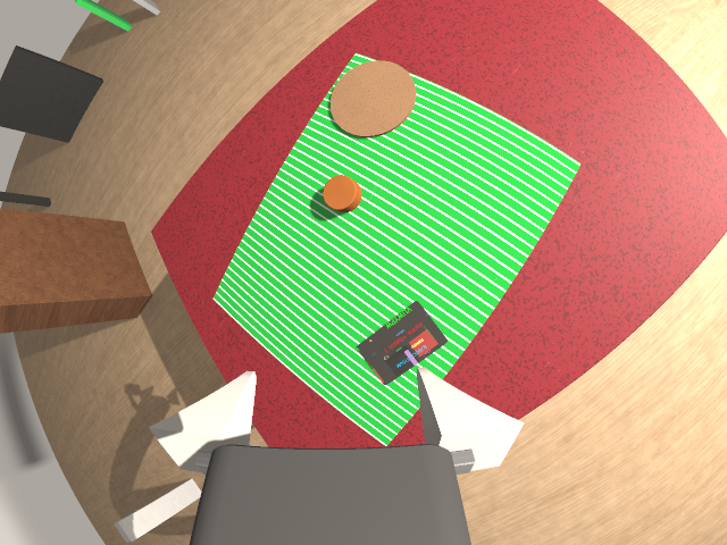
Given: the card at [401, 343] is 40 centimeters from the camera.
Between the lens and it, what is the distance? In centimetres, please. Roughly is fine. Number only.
40
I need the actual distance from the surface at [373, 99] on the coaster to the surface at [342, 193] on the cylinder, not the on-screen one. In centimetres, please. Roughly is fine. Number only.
14
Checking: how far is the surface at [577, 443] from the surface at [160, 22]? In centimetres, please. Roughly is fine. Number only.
362
